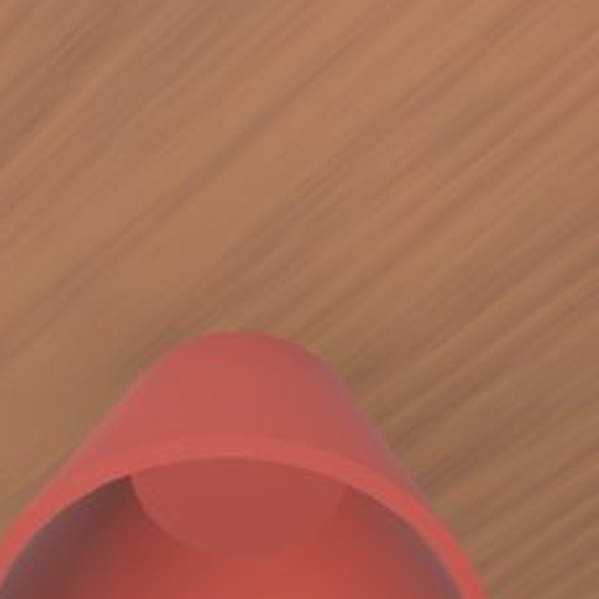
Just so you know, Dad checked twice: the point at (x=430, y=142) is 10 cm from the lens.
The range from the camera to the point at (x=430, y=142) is 10 cm.
